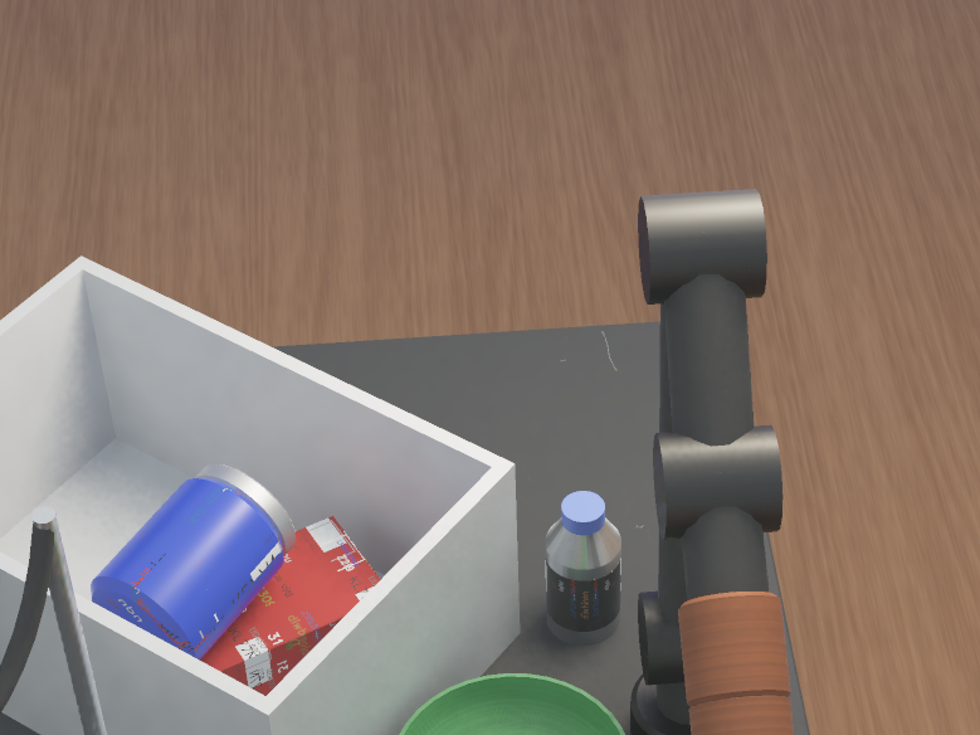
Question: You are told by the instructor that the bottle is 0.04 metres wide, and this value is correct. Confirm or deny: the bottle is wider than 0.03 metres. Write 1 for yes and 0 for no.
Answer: 1

